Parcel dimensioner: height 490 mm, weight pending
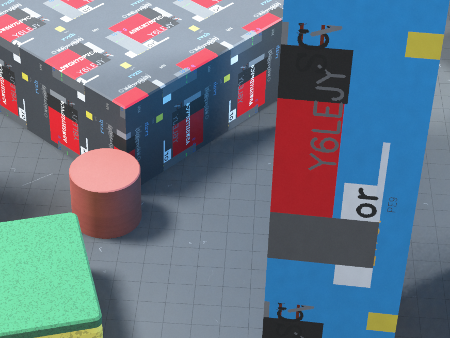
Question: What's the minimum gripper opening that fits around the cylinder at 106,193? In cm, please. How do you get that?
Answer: Depth: about 58.2 cm
Endpoints: (70, 194), (140, 192)
Size in pixels = sqrt((140 - 70)^2 + (194 - 192)^2) = 70 px
Focal length: about 1190 px
True size = depth * size in pixels / focal length = 58.2 * 70 / 1190 = 3.4 cm
